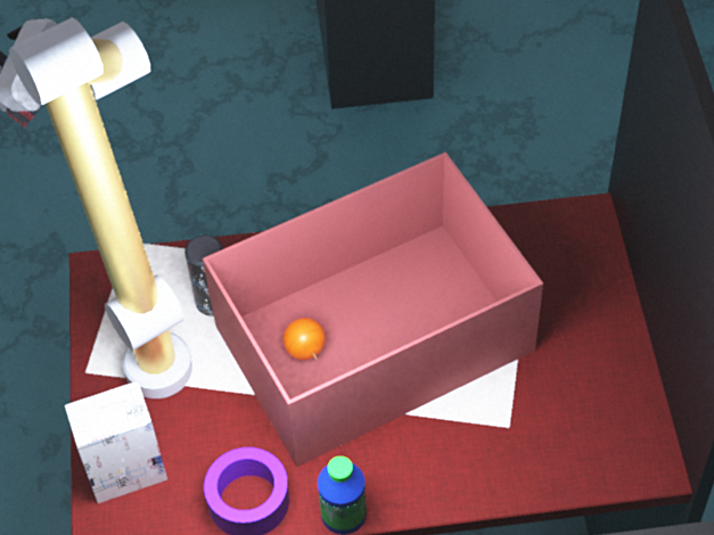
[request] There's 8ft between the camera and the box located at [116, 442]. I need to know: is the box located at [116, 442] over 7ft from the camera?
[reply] yes
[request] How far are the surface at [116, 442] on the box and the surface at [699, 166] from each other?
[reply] 3ft
